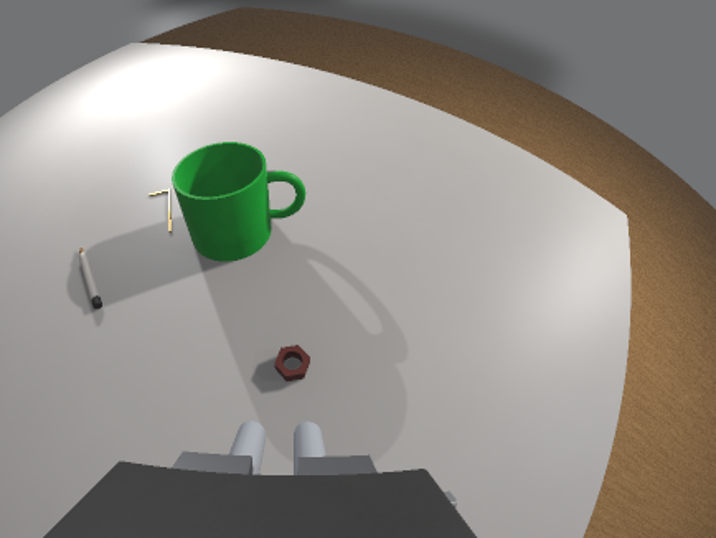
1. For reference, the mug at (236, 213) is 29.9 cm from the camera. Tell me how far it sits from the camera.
29.9 cm
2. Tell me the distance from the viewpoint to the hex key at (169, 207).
around 37.8 cm
